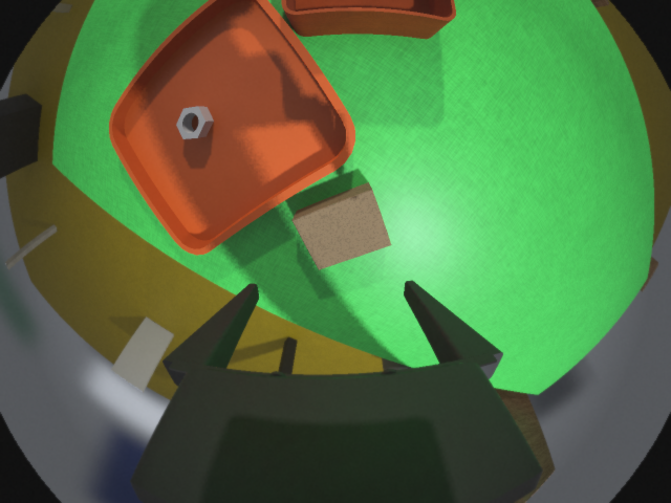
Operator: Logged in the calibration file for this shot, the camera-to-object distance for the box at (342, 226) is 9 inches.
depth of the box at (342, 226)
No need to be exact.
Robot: 9 inches
